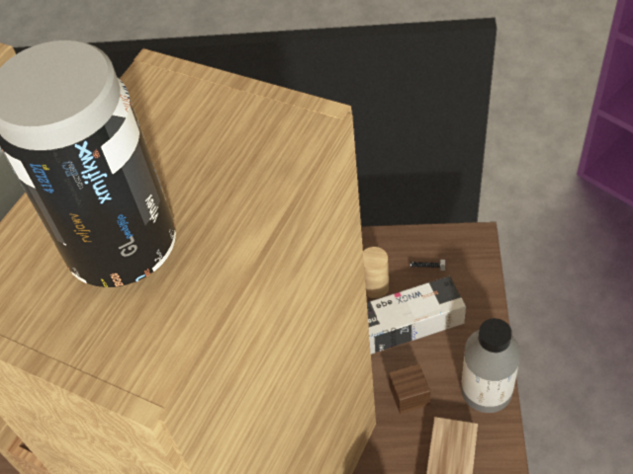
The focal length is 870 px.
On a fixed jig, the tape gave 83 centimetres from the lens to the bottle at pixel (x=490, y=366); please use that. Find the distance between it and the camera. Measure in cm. 83 centimetres.
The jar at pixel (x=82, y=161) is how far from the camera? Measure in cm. 39.1 centimetres.
